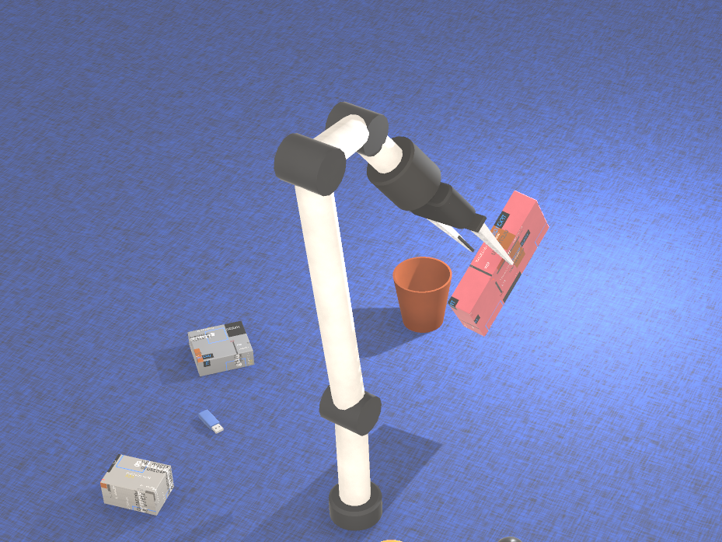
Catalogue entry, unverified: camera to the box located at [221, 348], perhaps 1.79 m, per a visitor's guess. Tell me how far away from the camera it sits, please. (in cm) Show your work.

Physical span ≈ 8.4 cm
Opposite edges: (193, 354), (249, 342)
Span in pixels = sqrt((249 - 193)^2 + (354 - 342)^2) = 57 px
Focal length ≈ 1610 px
Distance from the camera = focal length * physical span / span in pixels = 1610 * 8.4 / 57 = 237.3 cm
